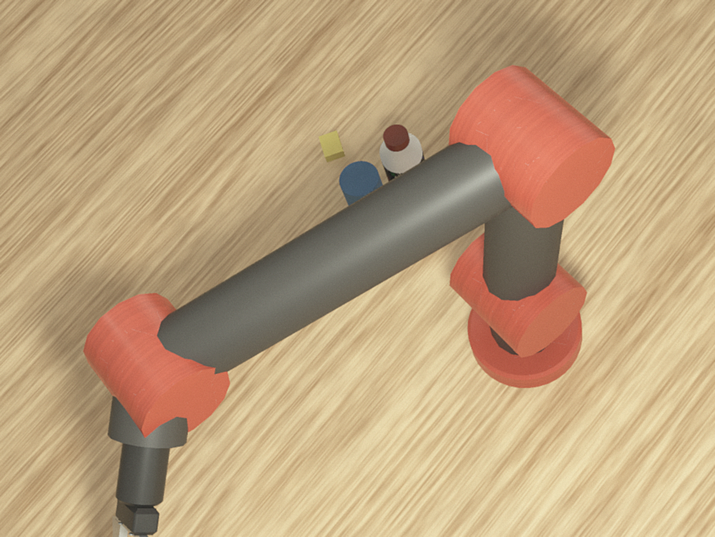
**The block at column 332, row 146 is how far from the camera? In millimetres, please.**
About 1477 mm.

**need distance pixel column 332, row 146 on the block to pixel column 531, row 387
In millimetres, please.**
About 414 mm.

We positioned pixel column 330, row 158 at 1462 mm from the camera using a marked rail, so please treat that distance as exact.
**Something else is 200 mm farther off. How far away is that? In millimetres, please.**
1662 mm.

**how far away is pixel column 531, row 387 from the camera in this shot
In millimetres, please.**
About 1280 mm.

